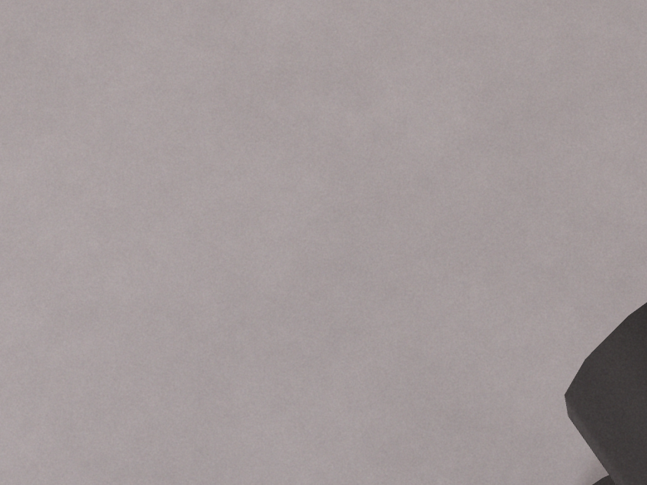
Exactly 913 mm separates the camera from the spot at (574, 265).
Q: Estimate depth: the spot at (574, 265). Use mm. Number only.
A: 913
